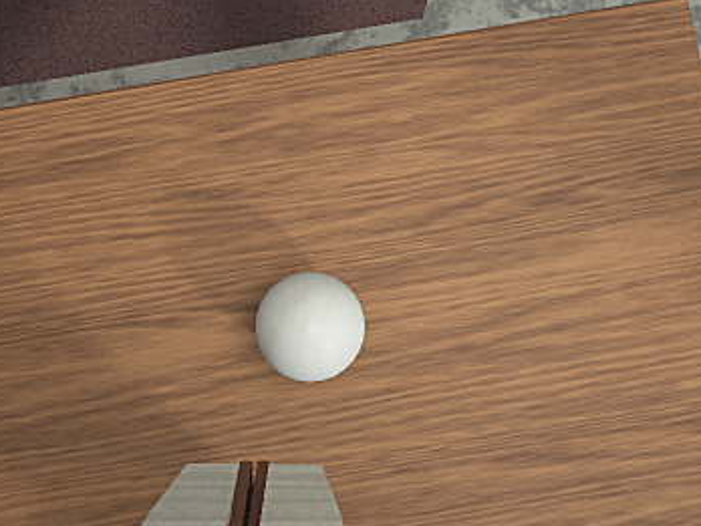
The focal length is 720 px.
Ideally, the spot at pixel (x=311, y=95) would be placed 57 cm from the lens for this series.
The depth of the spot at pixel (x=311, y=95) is 31.2 cm.
